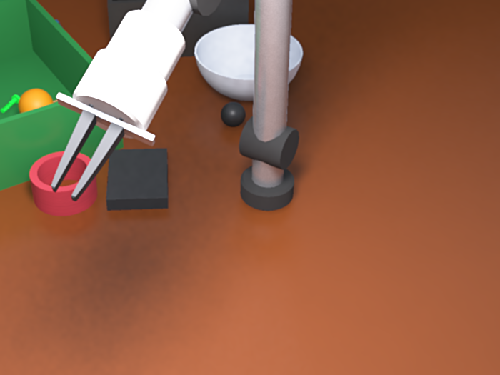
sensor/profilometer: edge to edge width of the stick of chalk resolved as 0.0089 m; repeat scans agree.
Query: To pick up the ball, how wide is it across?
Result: 0.04 m
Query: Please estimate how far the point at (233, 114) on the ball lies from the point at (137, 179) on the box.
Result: 0.22 m
